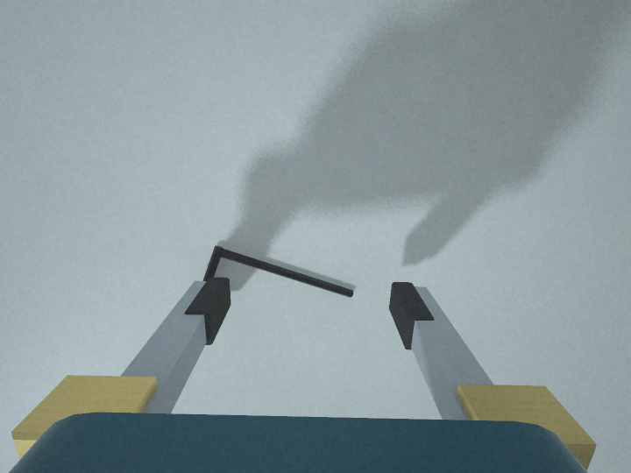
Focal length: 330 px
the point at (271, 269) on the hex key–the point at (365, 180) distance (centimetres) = 6.2
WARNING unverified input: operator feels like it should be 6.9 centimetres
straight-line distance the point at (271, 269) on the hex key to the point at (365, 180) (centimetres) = 6.2
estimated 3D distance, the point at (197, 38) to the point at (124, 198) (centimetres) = 7.4
